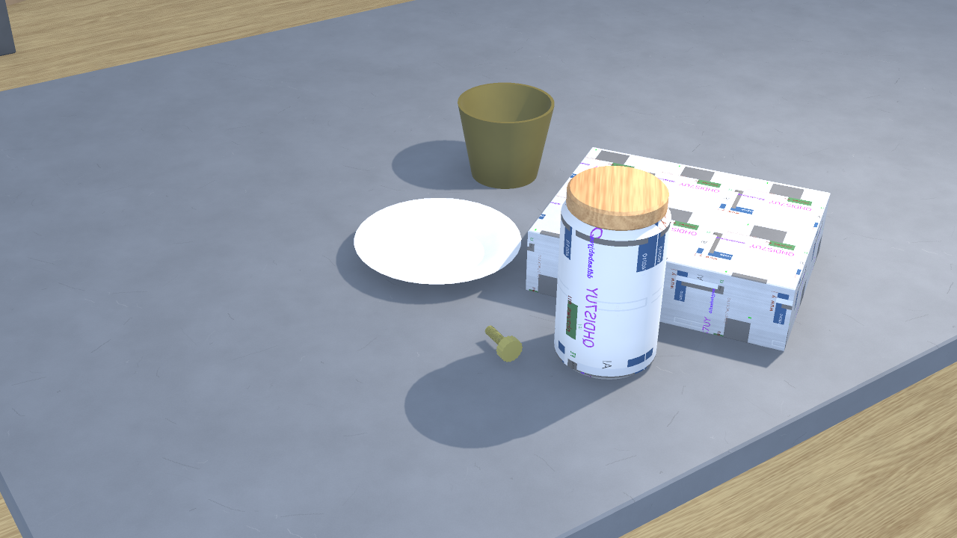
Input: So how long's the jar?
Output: 158 mm end to end.
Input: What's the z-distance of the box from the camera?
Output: It's 947 mm away.
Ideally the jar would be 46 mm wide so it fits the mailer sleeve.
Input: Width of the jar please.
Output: Roughly 77 mm.
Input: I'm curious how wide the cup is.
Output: I'd put it at 77 mm.
